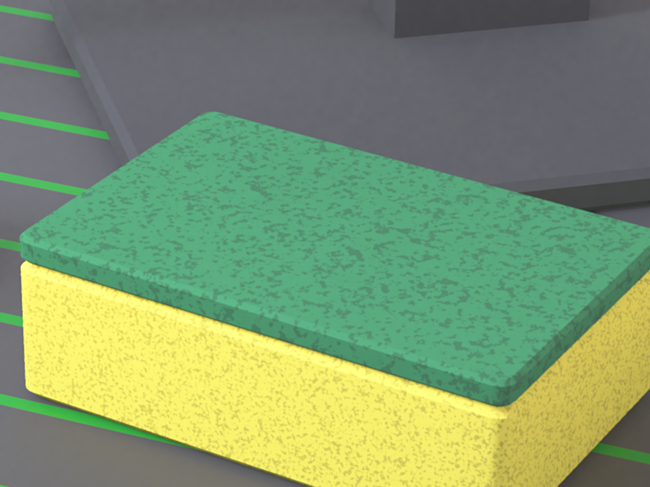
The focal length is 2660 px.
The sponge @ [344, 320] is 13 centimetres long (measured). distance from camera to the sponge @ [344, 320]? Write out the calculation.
Physical size = 13.0 cm (your figure)
Opposite edges: (20, 239), (634, 404)
Size in the image = sqrt((634 - 20)**2 + (404 - 239)**2) = 636 px
Depth = focal length * physical size / size in the image = 2660 * 13.0 / 636 = 54.4 cm
